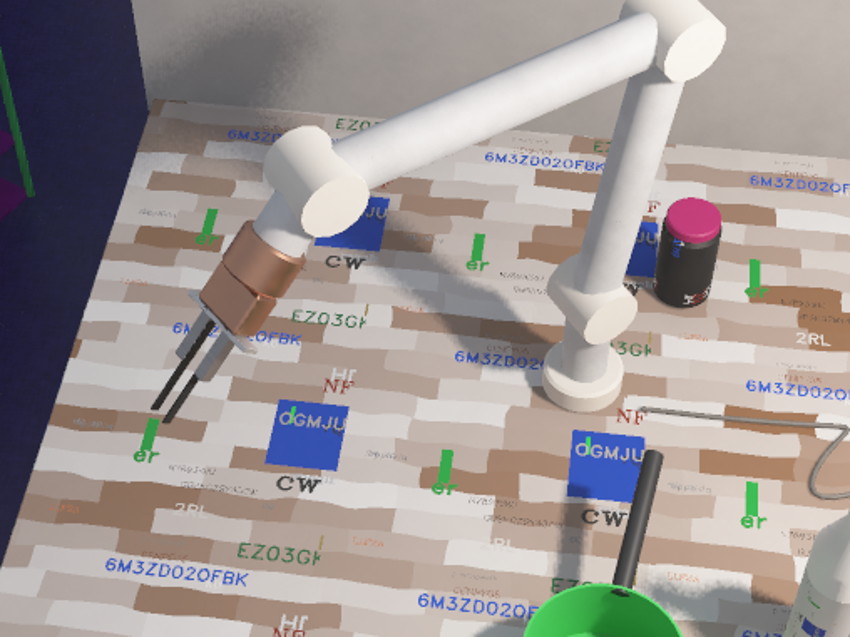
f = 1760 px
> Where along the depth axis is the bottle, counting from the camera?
1.76 m.
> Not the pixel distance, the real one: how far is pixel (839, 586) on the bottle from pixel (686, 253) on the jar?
0.53 m.
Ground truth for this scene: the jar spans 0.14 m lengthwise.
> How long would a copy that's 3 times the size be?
0.42 m.
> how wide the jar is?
0.07 m.
